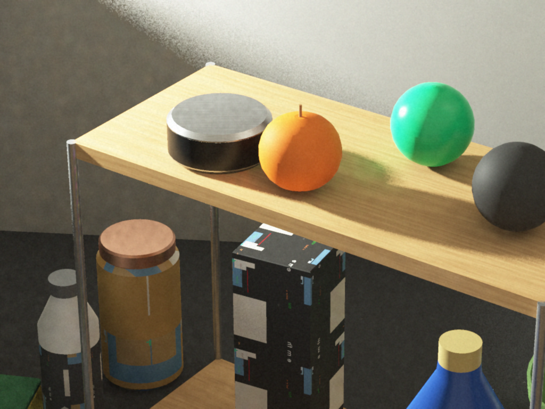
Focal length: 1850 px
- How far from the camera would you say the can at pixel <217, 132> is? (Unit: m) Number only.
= 1.45
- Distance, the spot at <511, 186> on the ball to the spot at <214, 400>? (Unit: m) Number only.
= 0.5
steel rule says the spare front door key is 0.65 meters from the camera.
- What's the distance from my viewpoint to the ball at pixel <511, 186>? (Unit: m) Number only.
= 1.34
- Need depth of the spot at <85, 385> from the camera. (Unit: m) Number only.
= 1.63
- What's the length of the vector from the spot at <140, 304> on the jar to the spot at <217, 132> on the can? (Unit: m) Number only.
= 0.32
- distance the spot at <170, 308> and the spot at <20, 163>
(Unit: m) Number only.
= 0.35
